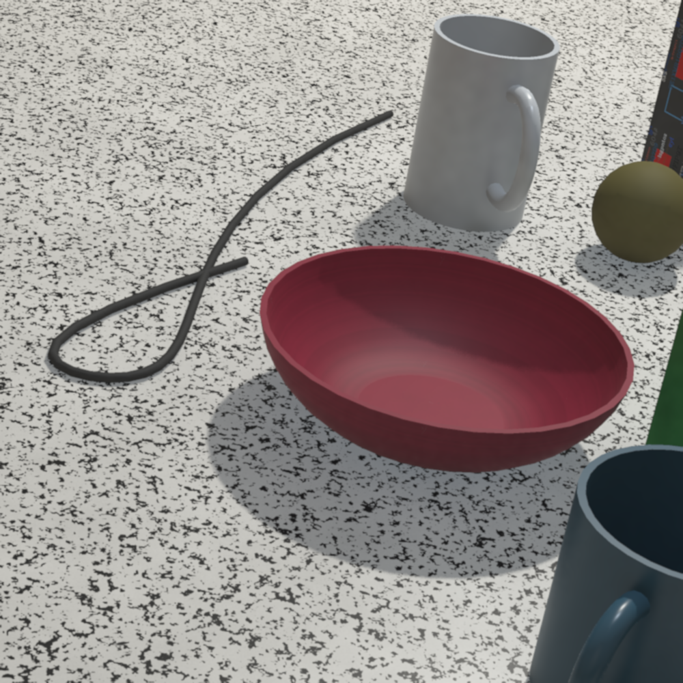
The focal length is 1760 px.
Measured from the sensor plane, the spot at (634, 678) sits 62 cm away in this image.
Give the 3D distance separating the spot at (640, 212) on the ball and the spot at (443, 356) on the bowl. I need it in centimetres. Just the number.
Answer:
18.3
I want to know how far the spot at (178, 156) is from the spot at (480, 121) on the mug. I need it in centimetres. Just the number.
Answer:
18.9
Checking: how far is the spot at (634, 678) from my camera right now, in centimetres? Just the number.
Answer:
62
